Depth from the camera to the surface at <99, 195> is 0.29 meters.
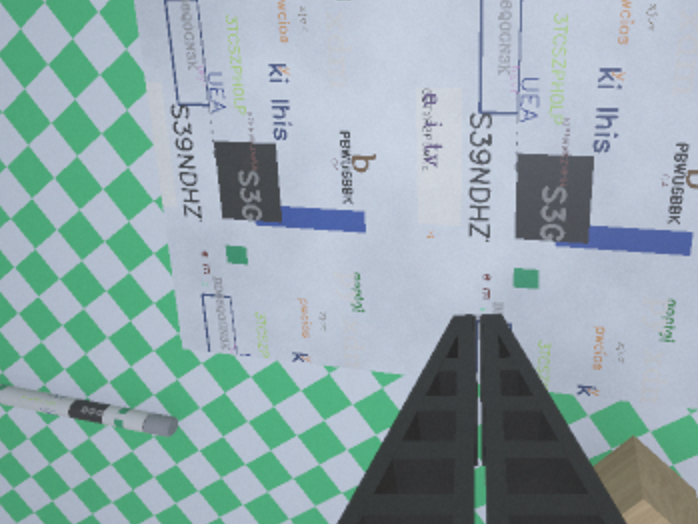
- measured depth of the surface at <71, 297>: 0.32 meters.
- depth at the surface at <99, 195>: 0.29 meters.
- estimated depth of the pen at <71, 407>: 0.336 meters.
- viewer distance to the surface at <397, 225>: 0.237 meters.
